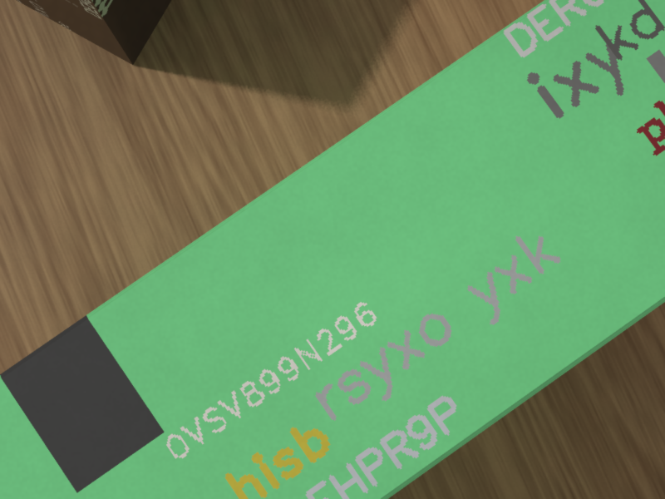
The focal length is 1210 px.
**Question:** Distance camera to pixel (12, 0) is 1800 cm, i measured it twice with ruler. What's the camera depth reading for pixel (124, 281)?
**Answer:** 48.8 cm

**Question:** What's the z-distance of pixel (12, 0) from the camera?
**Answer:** That 1800 cm doesn't fit this picture. I'd estimate 50.1 cm.

